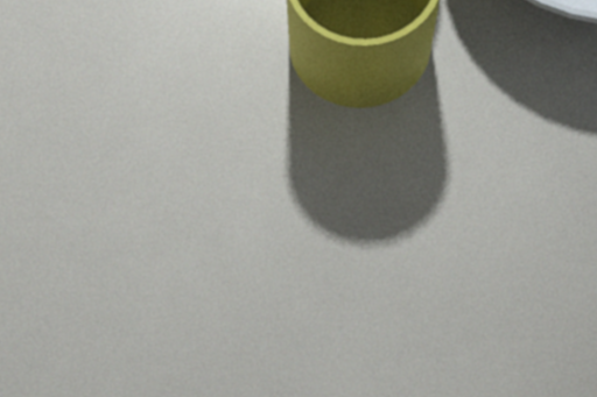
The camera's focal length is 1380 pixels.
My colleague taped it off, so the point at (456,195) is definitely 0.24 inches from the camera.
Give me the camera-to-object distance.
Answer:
It looks closer to 27.8 inches, so I'd double-check that 0.24 inches.
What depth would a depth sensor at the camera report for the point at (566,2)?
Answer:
Approximately 28.2 inches.
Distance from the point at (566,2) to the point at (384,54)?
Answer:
4.5 inches
